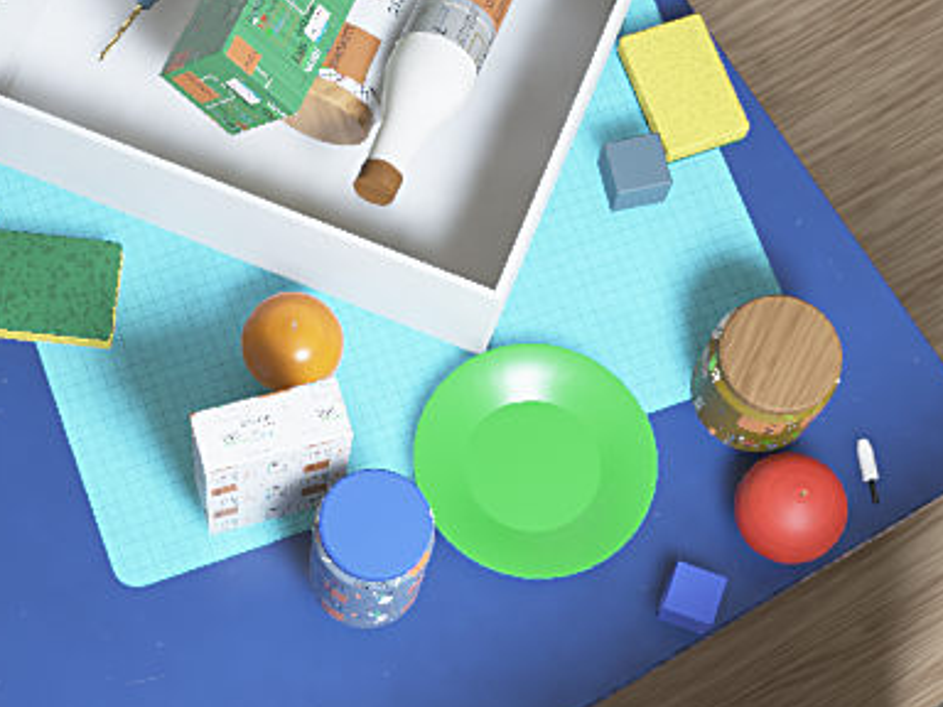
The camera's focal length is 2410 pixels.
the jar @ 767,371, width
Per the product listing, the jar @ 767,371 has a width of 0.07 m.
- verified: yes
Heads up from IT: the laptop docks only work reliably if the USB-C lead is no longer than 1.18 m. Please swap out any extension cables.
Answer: 0.07 m
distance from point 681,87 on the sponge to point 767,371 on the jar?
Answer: Around 0.2 m
